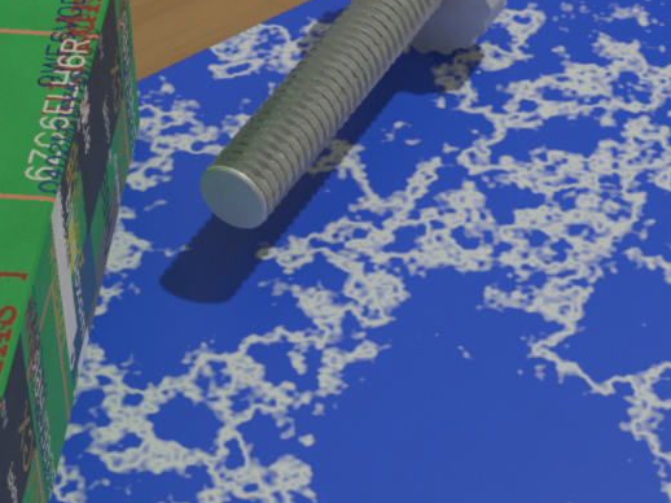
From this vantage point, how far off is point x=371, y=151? 0.651 meters
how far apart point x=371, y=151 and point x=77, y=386 0.113 meters
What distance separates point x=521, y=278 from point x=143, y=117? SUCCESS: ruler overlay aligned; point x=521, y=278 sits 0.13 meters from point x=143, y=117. 0.13 meters
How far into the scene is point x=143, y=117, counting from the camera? 0.725 meters
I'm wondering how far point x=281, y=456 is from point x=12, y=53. 0.128 meters
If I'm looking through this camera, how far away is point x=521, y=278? 0.675 meters
